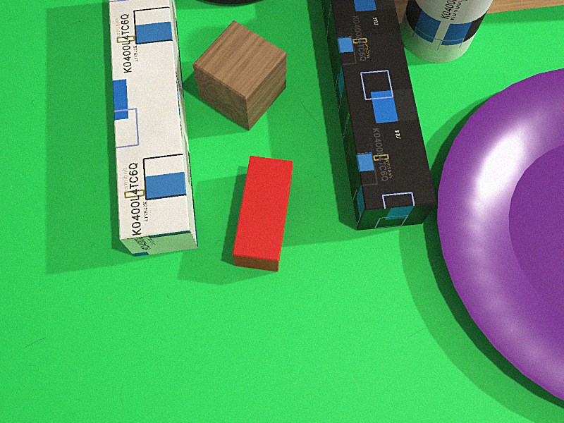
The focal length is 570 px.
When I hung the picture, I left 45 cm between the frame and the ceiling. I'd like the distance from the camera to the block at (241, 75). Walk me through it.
Actual size ≈ 5.8 cm
Edges: (206, 50), (276, 97)
Size in pixels = √((276 - 206)² + (97 - 50)²) = 84 px
Distance = focal length · actual size / size in pixels = 570 · 5.8 / 84 = 39.4 cm
